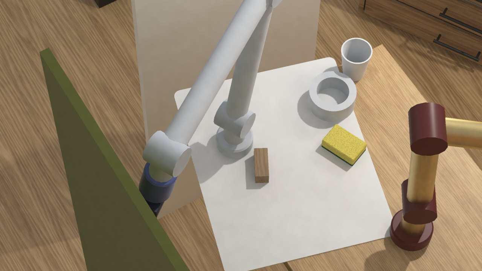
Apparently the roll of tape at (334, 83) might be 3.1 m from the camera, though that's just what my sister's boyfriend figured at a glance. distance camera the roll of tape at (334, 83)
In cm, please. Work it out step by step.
Actual size ≈ 10.9 cm
Edges: (308, 94), (355, 98)
Size in pixels = √((355 − 308)² + (98 − 94)²) = 47 px
Focal length ≈ 1330 px
Depth = focal length × actual size / size in pixels = 1330 × 10.9 / 47 = 308.4 cm
